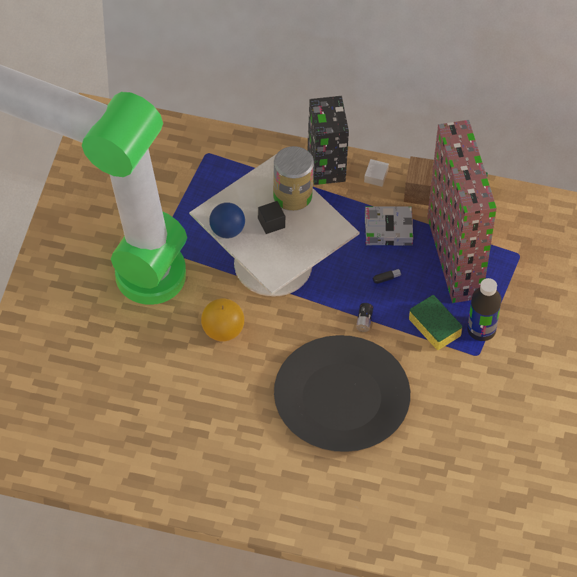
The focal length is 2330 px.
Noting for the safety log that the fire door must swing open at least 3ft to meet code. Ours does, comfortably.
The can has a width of 0.2ft.
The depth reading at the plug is 14.6ft.
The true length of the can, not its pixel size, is 0.4ft.
